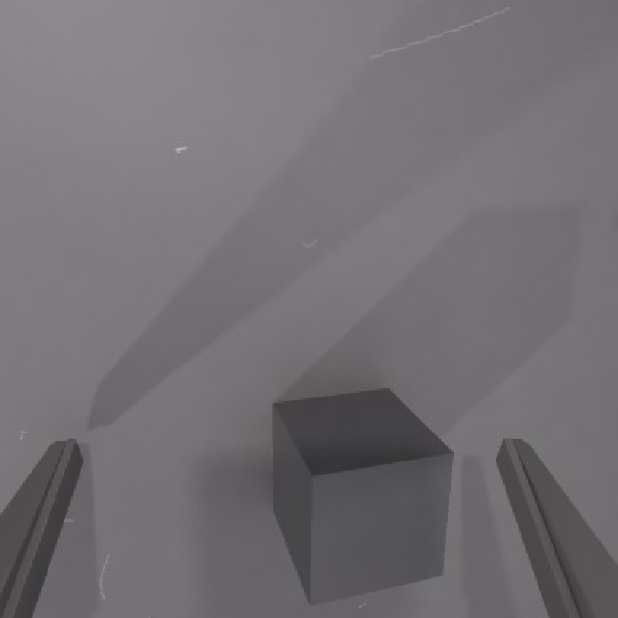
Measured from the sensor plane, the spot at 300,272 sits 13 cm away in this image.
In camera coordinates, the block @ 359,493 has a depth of 11.5 cm.
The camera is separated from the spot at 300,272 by 13 cm.
